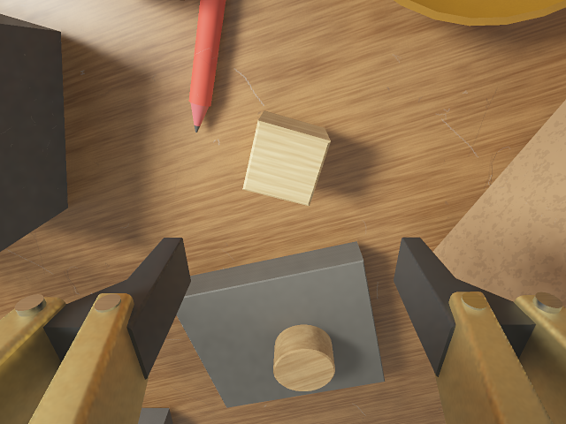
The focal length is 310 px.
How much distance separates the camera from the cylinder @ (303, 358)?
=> approx. 0.215 meters
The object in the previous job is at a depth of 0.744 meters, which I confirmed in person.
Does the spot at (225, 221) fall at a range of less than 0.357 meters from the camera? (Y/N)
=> Y
